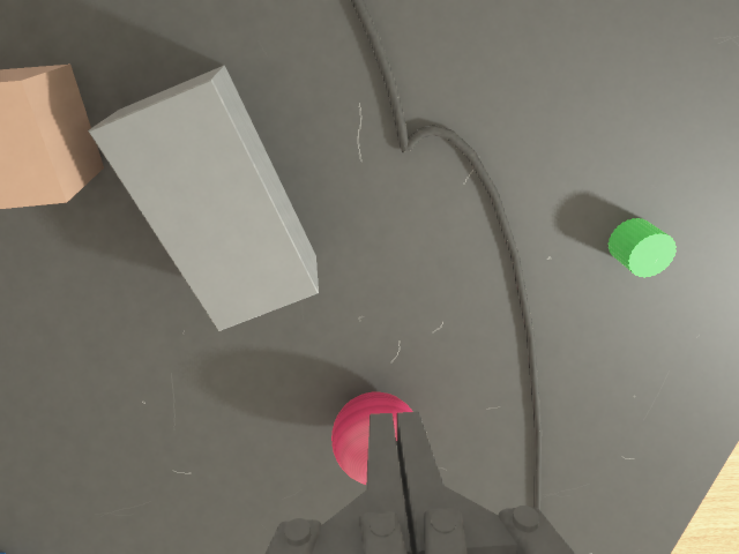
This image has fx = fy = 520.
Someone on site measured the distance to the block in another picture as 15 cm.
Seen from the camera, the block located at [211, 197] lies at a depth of 16 cm.
